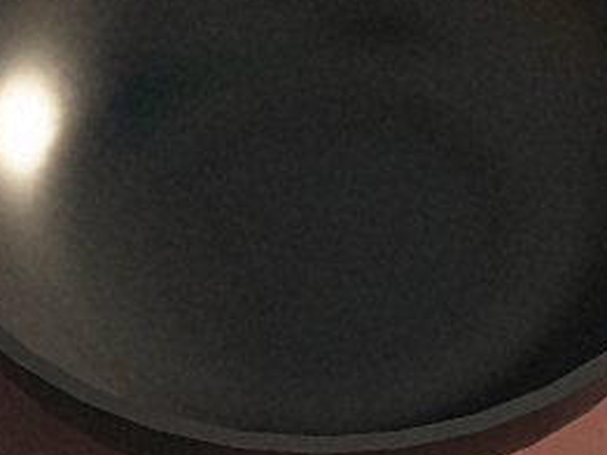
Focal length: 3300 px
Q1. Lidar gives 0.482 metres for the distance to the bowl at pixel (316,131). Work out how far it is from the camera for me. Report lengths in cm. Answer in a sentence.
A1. It's 48.2 cm away.

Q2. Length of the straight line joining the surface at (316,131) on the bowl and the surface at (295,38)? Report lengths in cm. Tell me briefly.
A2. 1.6 cm

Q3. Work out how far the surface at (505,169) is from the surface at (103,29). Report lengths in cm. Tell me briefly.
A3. Straight line: 6.2 cm.

